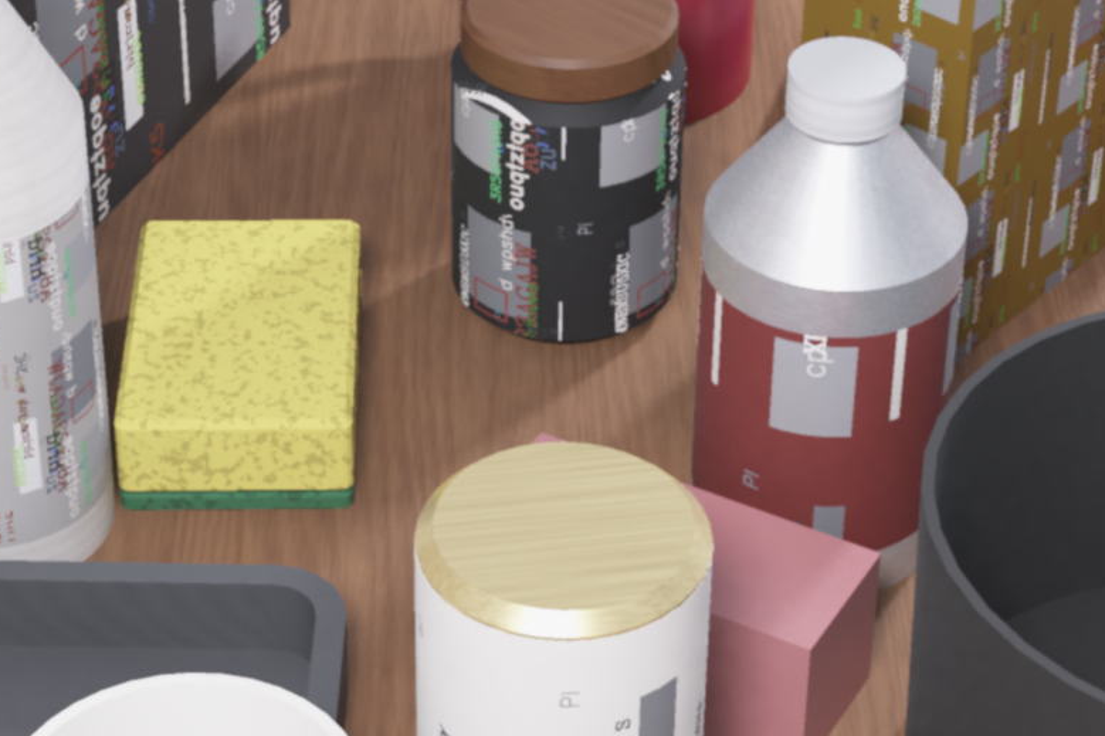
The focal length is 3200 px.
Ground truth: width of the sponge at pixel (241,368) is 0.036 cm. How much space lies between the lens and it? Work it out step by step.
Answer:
0.036 cm can't be right, so I'll go by the picture.
True span ≈ 6.6 cm
Opposite edges: (122, 365), (358, 365)
Span in pixels = 358 − 122 = 236 px
Distance = focal length × true span ÷ span in pixels = 3200 × 6.6 ÷ 236 = 89.5 cm
